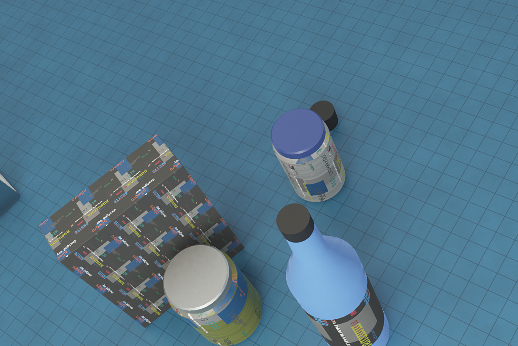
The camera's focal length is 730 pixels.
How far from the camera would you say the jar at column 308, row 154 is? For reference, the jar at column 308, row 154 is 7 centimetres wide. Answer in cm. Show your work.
True size ≈ 7.0 cm (your figure)
Edges: (282, 167), (333, 142)
Size in pixels = √((333 - 282)² + (167 - 142)²) = 57 px
Depth = focal length × true size / size in pixels = 730 × 7.0 / 57 = 89.6 cm
